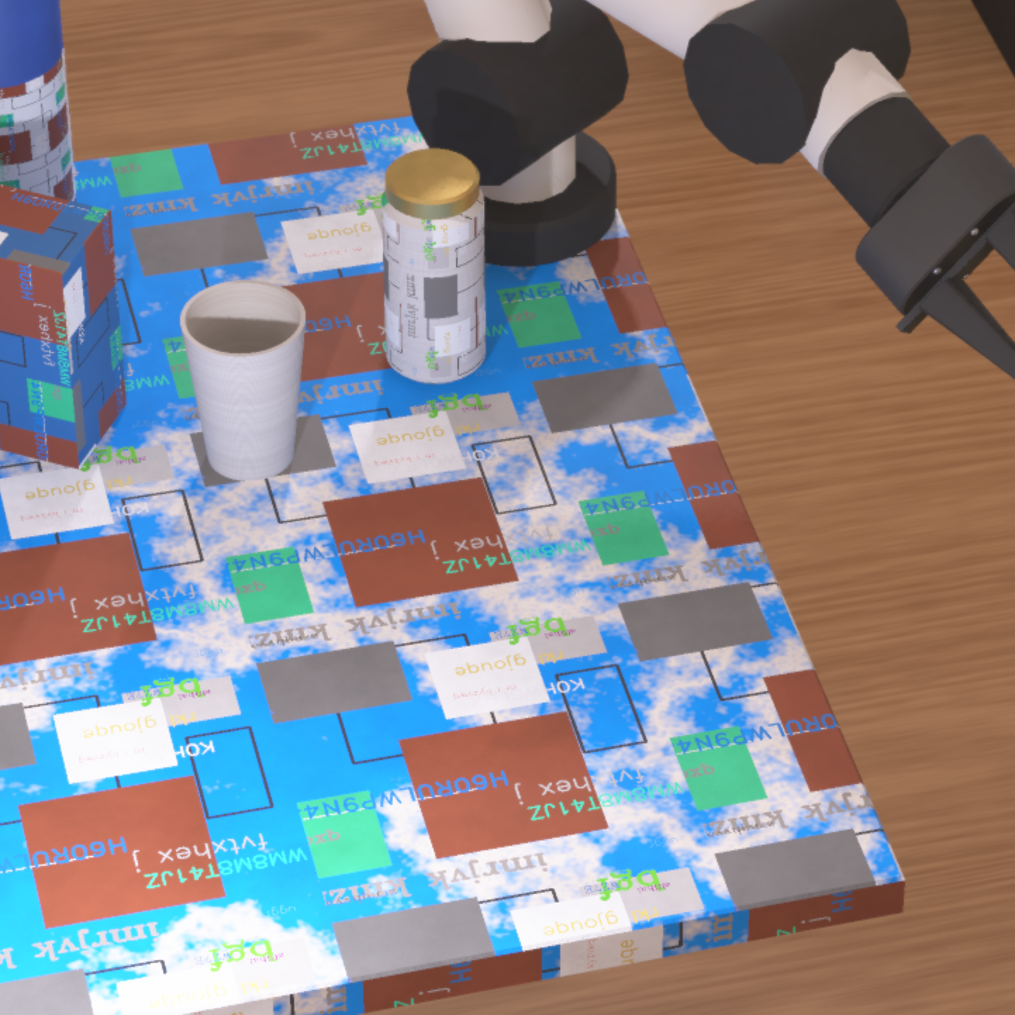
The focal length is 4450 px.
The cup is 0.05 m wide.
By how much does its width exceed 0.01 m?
That would be 0.04 m.
